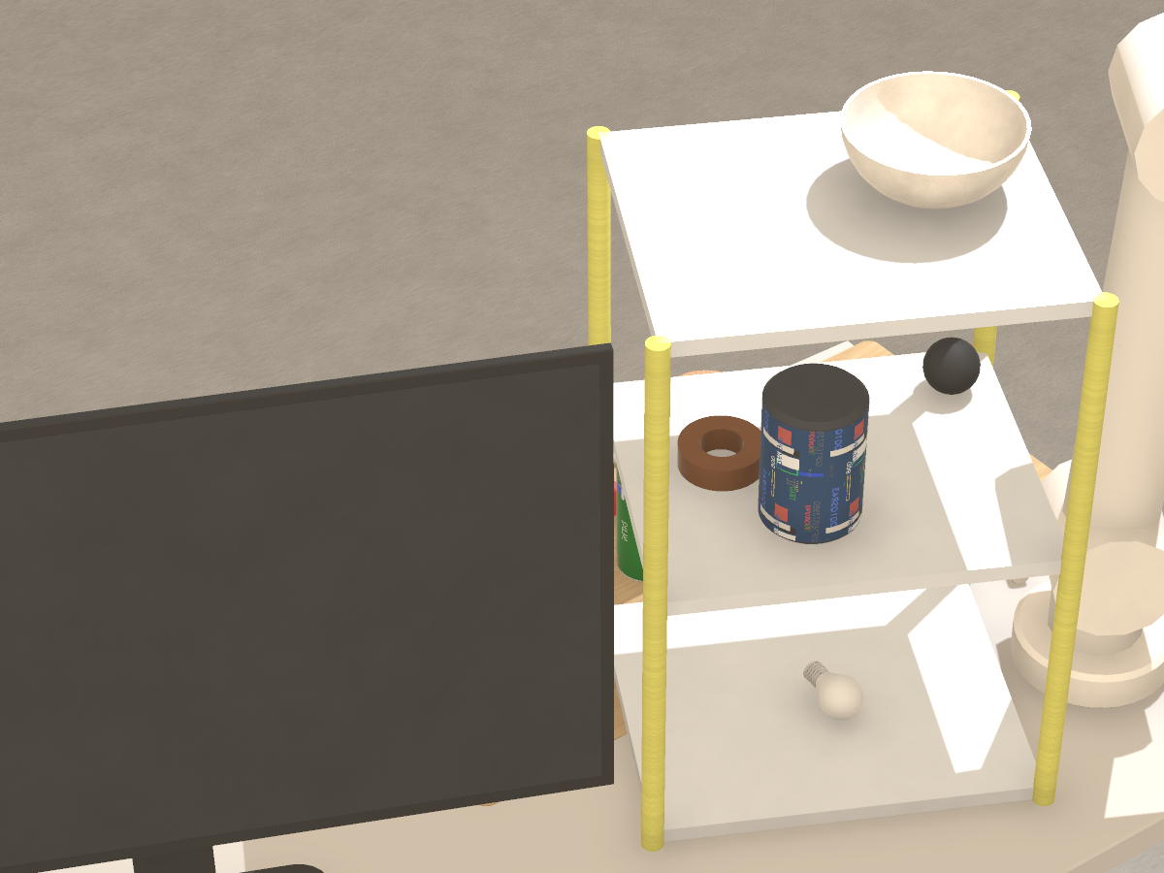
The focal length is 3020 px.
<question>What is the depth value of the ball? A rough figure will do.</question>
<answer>7 ft</answer>
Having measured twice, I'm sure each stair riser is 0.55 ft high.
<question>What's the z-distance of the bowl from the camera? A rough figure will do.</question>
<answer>7 ft</answer>
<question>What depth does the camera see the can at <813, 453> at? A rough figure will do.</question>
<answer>7 ft</answer>
